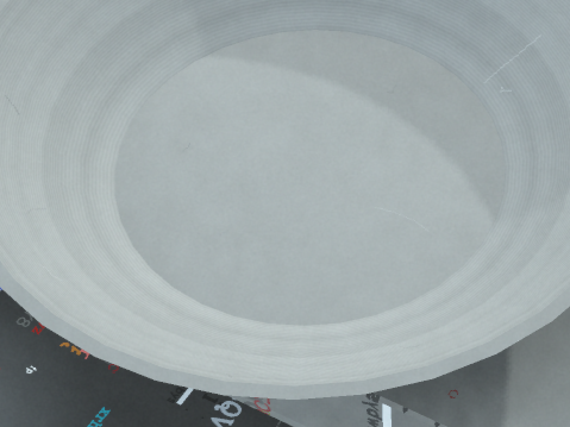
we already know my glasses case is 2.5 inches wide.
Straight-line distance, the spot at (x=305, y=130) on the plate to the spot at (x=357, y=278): 1.6 inches.
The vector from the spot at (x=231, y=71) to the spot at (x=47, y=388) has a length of 3.1 inches.
